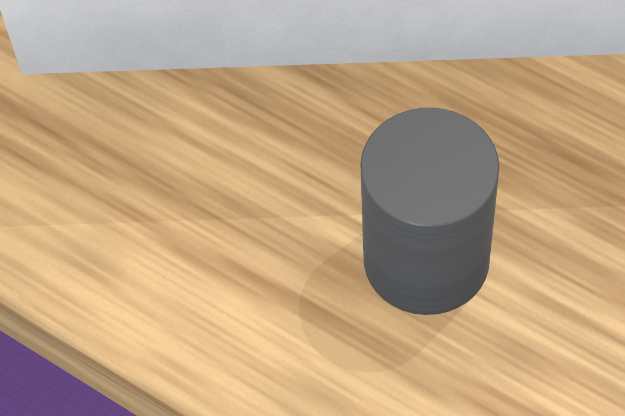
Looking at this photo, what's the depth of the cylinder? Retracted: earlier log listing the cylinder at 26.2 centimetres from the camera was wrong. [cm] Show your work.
Actual size ≈ 3.4 cm
Opposite edges: (362, 211), (494, 211)
Size in the image = 494 - 362 = 132 px
Focal length ≈ 1700 px
Distance = focal length * actual size / size in the image = 1700 * 3.4 / 132 = 43.8 cm
